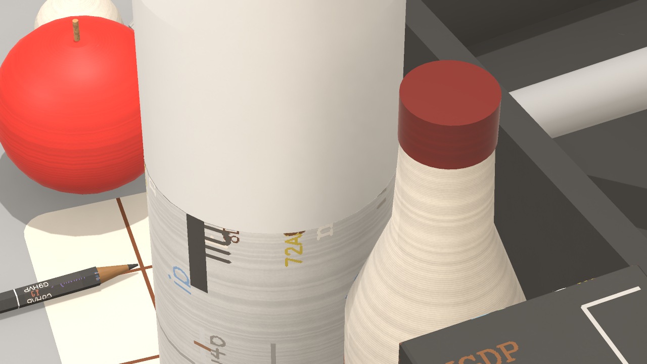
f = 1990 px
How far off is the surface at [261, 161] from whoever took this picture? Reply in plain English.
Looks like 62.6 centimetres.
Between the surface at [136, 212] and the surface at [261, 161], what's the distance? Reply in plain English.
~26.3 centimetres
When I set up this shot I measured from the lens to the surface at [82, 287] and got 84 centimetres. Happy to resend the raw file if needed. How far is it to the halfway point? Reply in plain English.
That comes to 42 centimetres.
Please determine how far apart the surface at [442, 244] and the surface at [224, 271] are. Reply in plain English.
It comes to 9.3 centimetres.
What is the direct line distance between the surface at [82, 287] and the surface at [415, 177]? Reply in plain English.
28.4 centimetres
